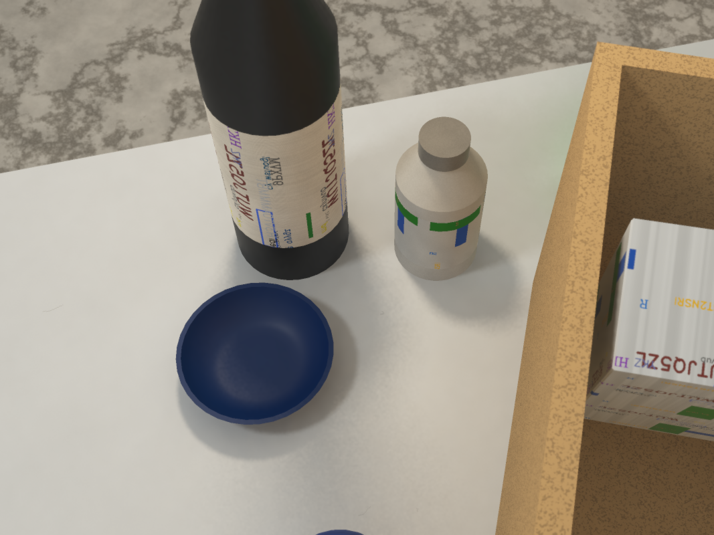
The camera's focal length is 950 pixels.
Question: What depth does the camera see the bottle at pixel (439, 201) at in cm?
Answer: 55.4 centimeters

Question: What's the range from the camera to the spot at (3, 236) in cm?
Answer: 65.2 centimeters

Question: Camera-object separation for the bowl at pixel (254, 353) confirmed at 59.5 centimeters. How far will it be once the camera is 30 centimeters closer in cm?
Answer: 29.5 centimeters

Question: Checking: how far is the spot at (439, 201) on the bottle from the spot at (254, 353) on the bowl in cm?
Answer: 15.1 centimeters

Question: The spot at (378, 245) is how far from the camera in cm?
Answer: 63.9 centimeters

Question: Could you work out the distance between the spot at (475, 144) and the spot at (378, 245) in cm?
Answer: 11.1 centimeters

